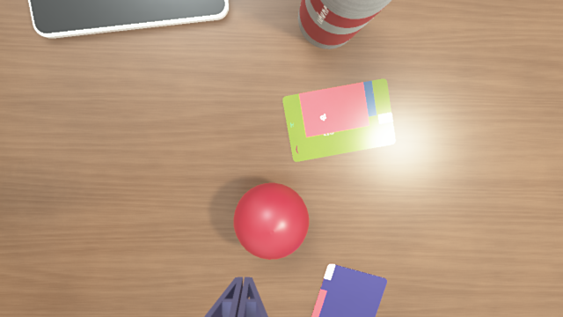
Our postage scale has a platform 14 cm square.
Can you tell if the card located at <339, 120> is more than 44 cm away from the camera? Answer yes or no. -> No
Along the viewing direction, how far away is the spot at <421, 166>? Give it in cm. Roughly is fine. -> 30 cm
